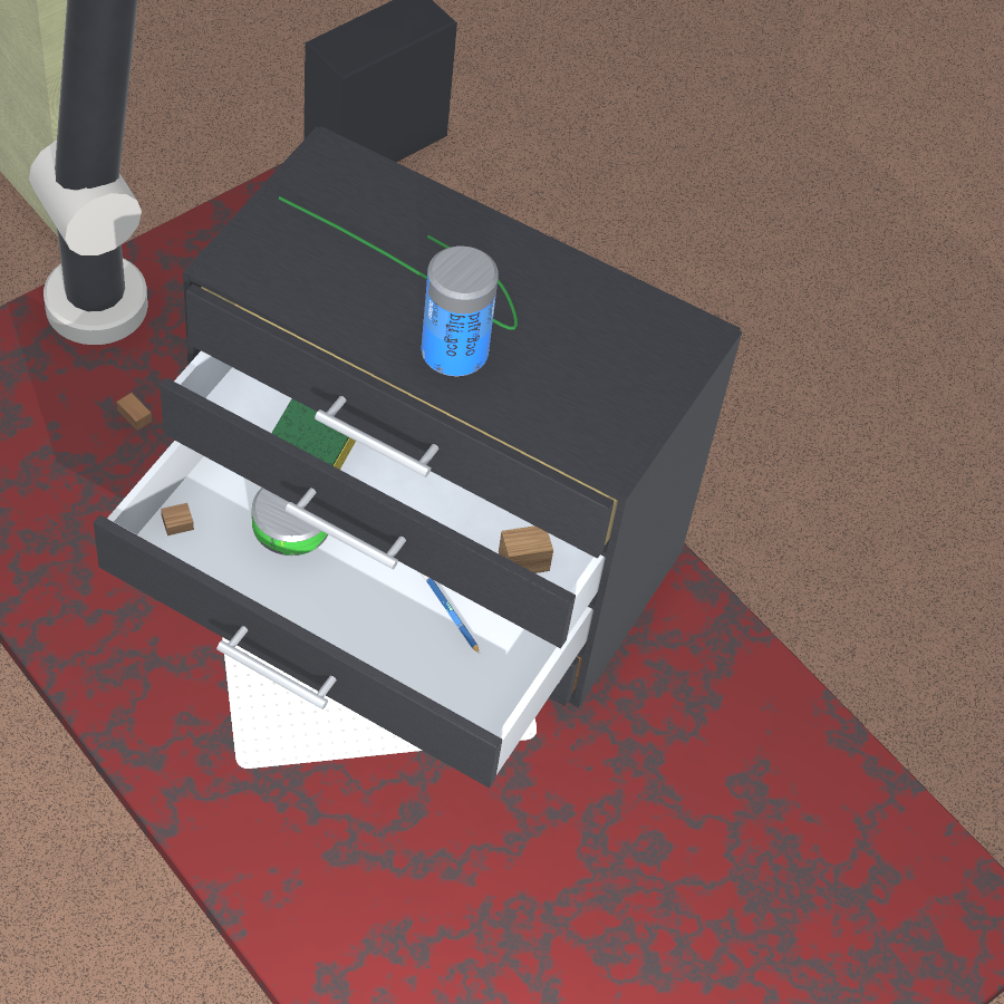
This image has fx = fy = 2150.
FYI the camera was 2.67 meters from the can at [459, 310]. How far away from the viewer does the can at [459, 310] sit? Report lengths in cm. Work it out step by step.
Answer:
Distance ≈ 267.0 cm (from the question)
So the depth is 267.0 cm.
